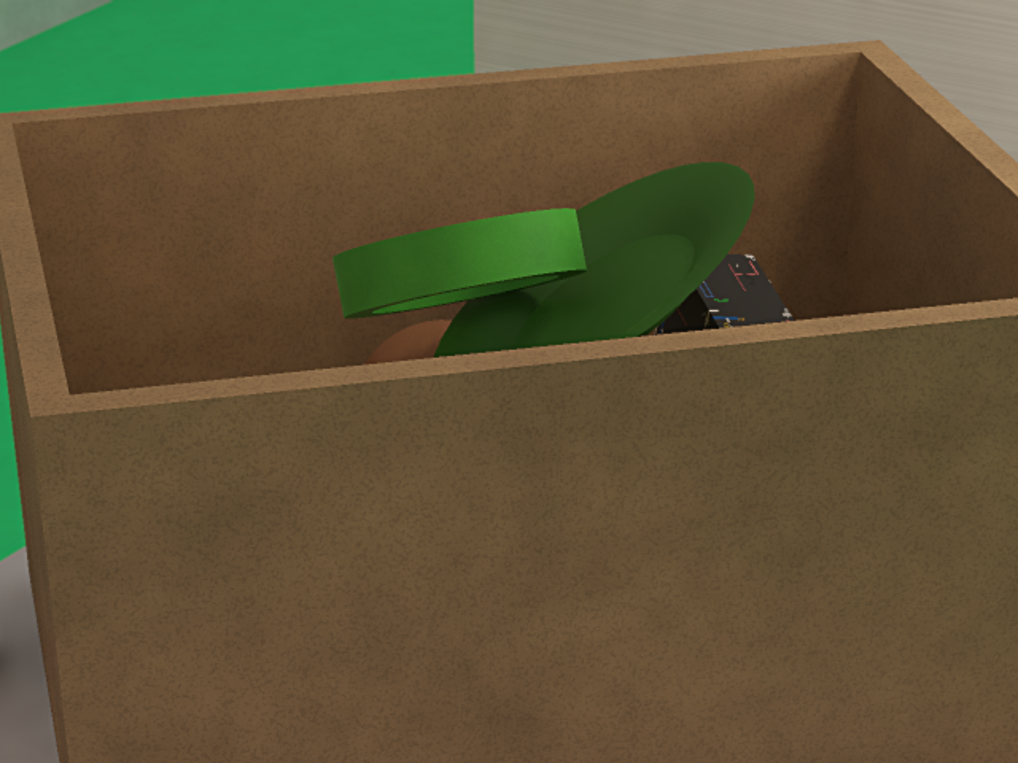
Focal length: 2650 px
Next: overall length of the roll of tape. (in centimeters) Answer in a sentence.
It comes to about 9.6 cm.

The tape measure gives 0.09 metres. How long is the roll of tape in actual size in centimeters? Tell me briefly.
9 cm, as you mentioned.

